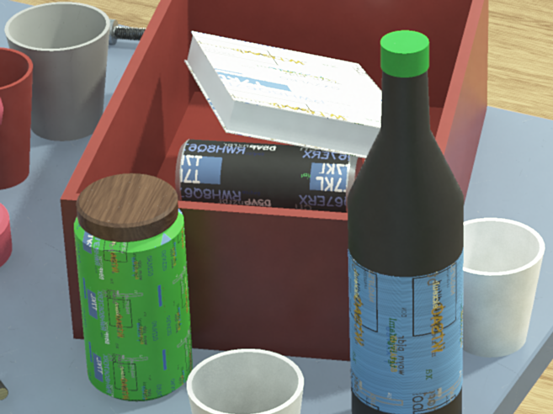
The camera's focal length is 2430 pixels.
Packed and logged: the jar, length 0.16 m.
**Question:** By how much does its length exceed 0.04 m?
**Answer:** 0.12 m.

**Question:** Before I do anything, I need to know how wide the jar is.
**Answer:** Around 0.07 m.

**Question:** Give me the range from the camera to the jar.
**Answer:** Around 1.66 m.

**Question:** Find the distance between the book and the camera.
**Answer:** Around 1.8 m.

